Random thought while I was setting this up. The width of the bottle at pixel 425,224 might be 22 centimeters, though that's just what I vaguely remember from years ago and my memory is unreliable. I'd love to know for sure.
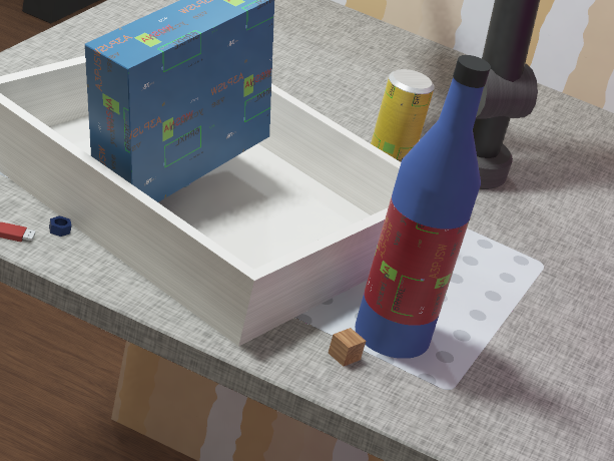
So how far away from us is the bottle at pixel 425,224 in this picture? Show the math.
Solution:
Physical span ≈ 7.4 cm
Edge pixels: (392, 194), (469, 218)
Span in pixels = √((469 − 392)² + (218 − 194)²) = 81 px
Focal length ≈ 1370 px
Distance = focal length × physical span / span in pixels = 1370 × 7.4 / 81 = 125.2 cm
